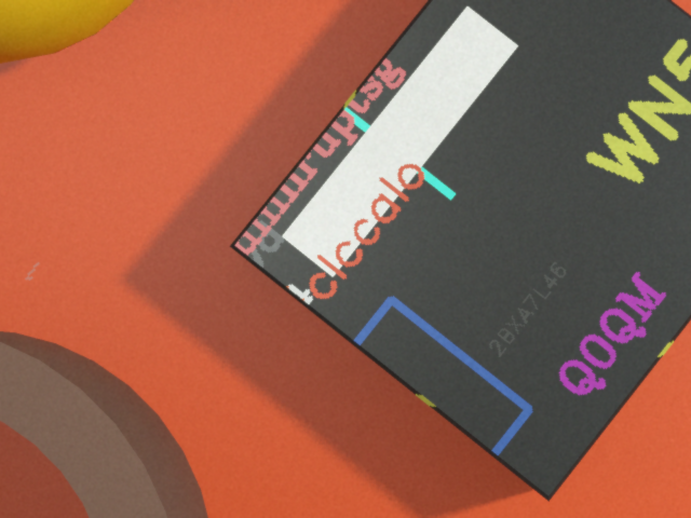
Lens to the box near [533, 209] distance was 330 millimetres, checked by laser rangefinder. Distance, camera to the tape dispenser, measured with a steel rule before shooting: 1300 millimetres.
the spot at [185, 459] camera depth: 357 millimetres
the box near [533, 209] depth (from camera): 330 millimetres
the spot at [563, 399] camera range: 327 millimetres
